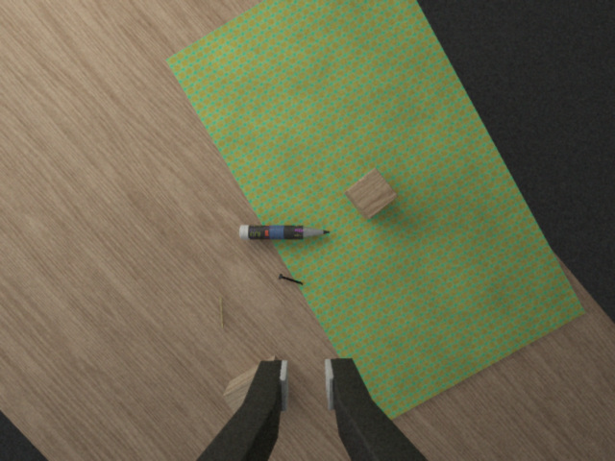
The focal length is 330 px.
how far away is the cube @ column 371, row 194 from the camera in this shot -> 359 mm
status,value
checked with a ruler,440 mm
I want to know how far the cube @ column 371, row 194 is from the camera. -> 440 mm
